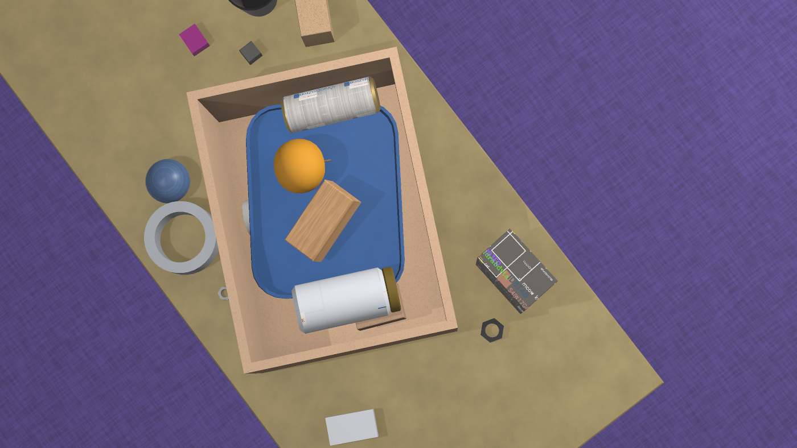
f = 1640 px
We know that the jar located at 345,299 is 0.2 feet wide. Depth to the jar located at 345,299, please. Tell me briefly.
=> 6.8 feet from the camera.
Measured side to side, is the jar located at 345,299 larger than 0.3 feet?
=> nope
